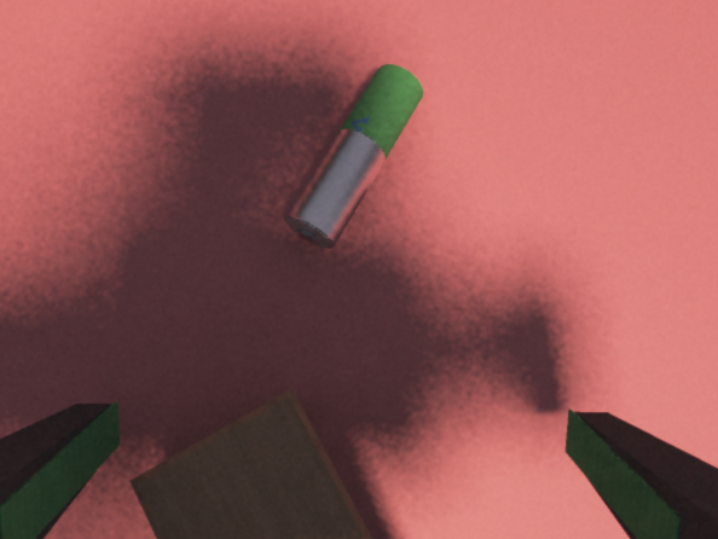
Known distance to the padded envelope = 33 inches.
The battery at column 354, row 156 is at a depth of 5 inches.
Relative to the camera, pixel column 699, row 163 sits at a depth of 6 inches.
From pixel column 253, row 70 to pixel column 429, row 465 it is 5 inches.
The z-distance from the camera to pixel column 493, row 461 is 5 inches.
